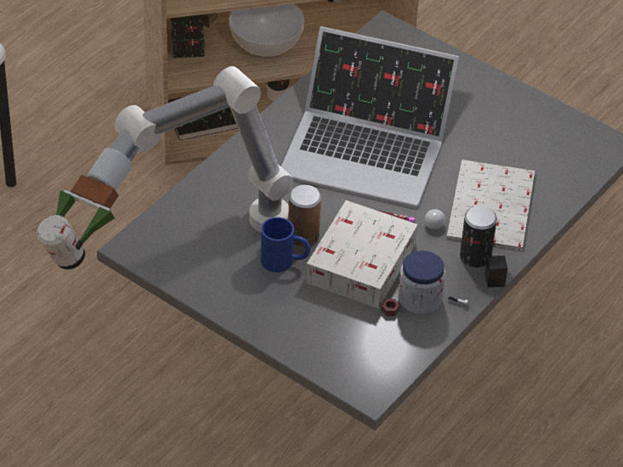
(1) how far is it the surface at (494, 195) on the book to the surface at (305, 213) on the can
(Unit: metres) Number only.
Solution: 0.44
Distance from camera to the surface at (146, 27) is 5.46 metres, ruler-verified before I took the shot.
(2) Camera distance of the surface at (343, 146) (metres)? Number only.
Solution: 4.47
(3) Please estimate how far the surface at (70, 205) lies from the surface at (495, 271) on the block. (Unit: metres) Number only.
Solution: 0.87
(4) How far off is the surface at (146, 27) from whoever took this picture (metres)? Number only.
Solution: 5.46
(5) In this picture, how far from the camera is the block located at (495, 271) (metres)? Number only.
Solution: 4.18
